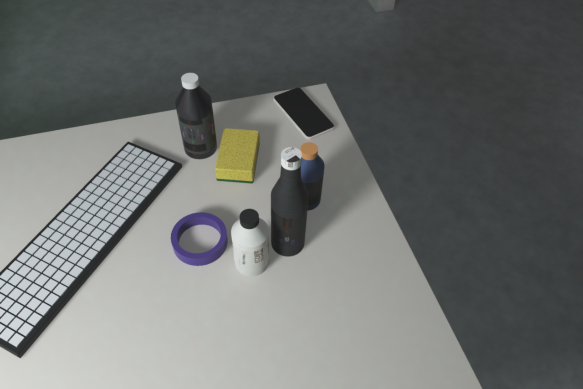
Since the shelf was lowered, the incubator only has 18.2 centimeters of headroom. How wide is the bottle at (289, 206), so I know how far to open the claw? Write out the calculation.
Distance ≈ 80.2 cm
Edge pixels: (271, 201), (308, 201)
Apparent span = 308 − 271 = 37 px
Focal length ≈ 520 px
Real span = distance × apparent span / focal length = 80.2 × 37 / 520 = 5.7 cm
